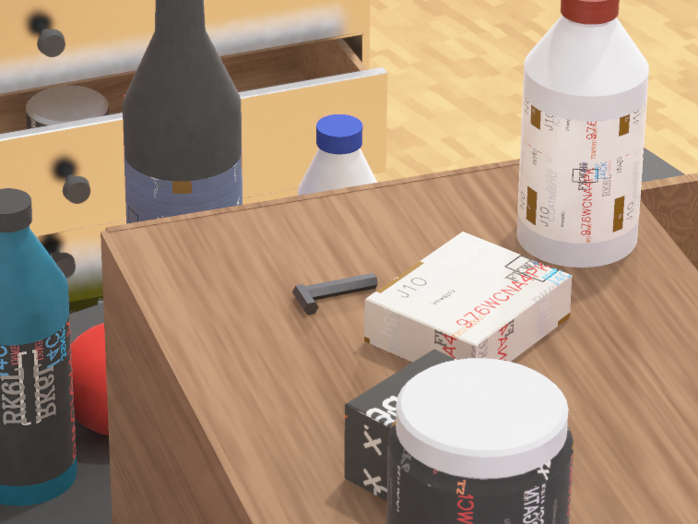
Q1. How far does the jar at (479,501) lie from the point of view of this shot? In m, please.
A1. about 1.32 meters

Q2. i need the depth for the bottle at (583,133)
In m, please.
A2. about 1.59 meters

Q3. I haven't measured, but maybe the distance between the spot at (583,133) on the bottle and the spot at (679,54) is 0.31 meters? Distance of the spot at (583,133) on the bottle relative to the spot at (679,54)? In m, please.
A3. about 2.36 meters

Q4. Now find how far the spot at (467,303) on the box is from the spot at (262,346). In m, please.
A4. about 0.11 meters

